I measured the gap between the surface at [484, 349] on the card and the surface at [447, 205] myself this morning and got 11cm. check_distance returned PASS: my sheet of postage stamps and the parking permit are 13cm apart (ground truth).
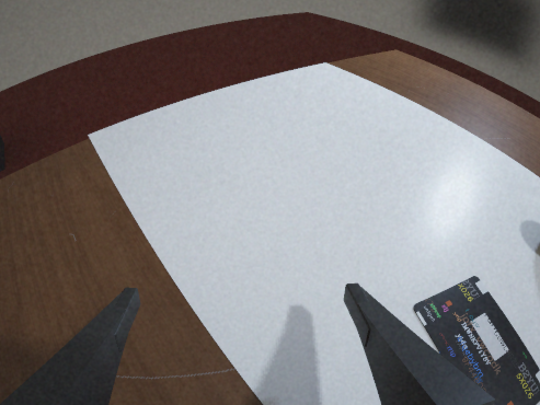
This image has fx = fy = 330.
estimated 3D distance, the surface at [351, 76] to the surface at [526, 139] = 23cm
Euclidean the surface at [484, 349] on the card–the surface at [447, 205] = 11cm
